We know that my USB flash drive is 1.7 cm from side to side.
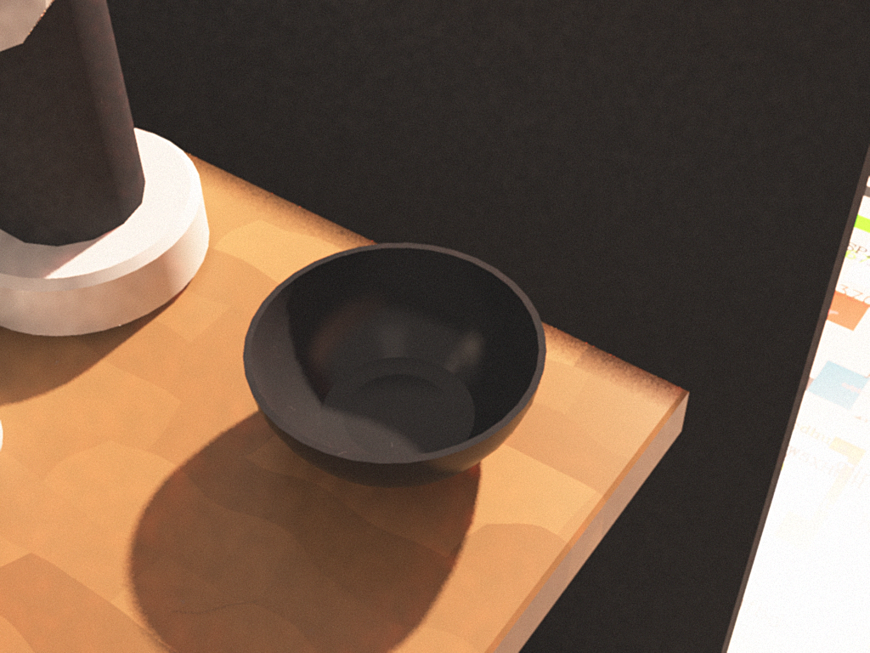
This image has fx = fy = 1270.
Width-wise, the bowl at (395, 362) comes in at 11.5 cm.
